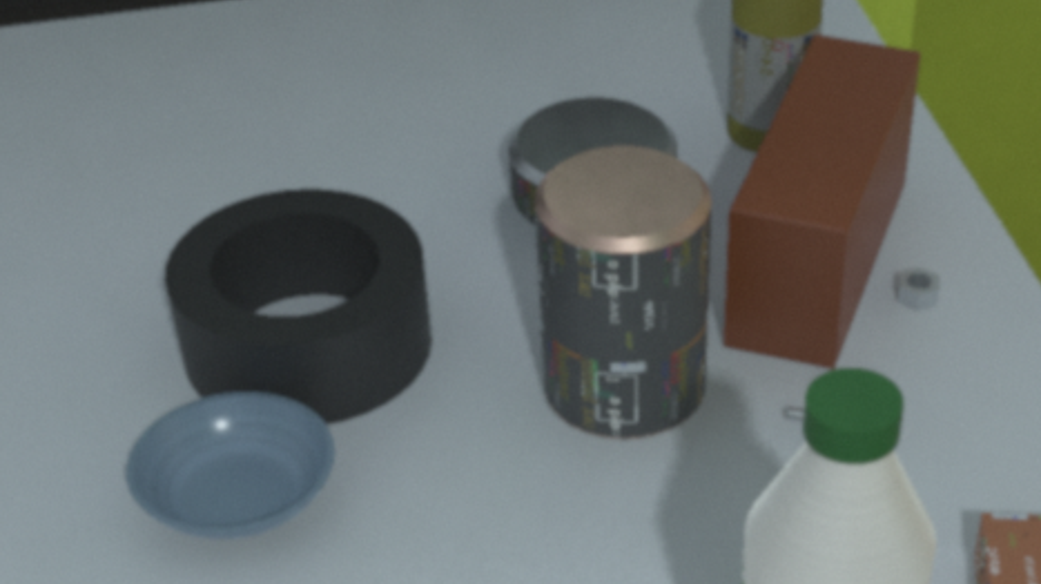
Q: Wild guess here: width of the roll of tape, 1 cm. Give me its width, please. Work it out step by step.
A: Distance ≈ 83.0 cm
Edge pixels: (174, 321), (426, 294)
Size in pixels = sqrt((426 - 174)^2 + (321 - 294)^2) = 253 px
Focal length ≈ 1880 px
True size = distance * size in pixels / focal length = 83.0 * 253 / 1880 = 11.2 cm
